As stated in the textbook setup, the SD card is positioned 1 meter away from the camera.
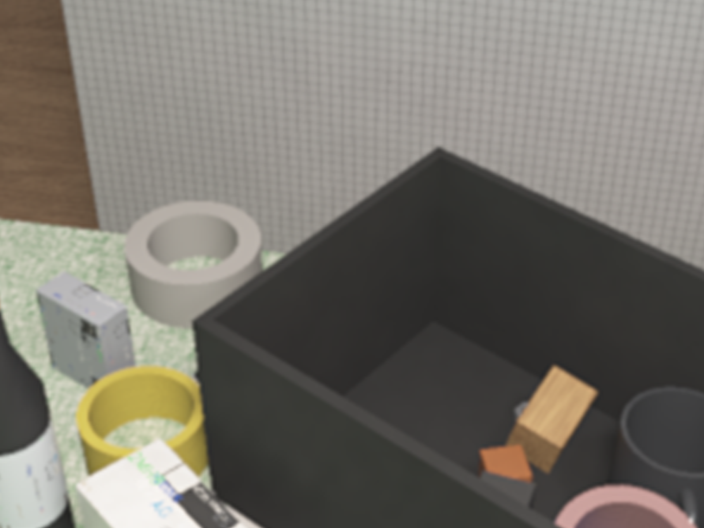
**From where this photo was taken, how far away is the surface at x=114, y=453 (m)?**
I'd say 0.94 meters.

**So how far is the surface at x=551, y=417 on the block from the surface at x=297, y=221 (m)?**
Close to 0.59 meters.

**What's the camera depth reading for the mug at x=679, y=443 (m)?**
The mug at x=679, y=443 sits about 0.946 meters away.

